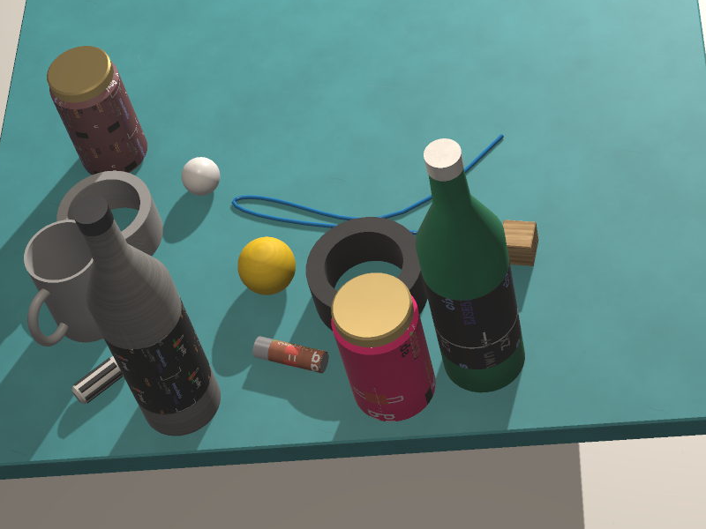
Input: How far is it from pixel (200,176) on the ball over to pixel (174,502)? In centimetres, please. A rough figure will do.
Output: Approx. 84 cm
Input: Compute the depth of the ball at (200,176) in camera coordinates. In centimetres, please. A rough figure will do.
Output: Approx. 174 cm
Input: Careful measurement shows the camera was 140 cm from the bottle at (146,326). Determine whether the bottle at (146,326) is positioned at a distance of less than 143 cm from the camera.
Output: Yes
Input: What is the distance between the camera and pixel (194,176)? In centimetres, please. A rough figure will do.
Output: Approx. 167 cm
